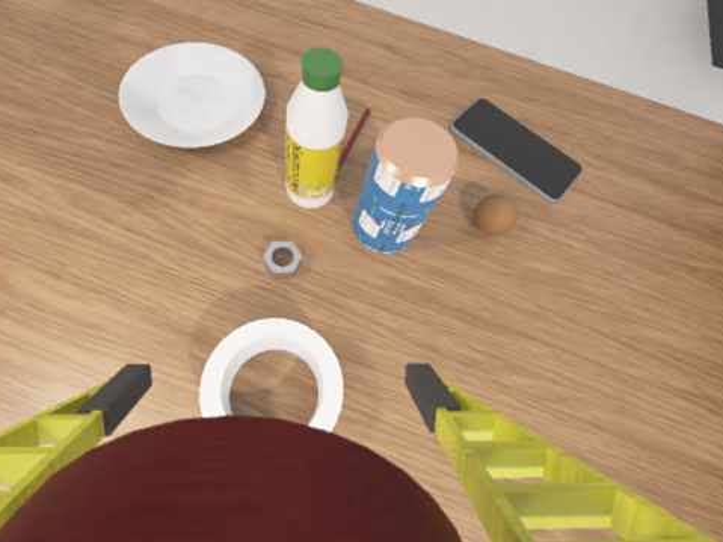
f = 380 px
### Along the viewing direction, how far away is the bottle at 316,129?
29.7 centimeters.

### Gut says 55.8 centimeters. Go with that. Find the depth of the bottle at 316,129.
29.7 centimeters.

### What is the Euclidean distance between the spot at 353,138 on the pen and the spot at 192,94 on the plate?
19.5 centimeters.

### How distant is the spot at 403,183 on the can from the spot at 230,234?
18.5 centimeters.

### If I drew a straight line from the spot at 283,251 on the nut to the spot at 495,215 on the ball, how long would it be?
21.2 centimeters.

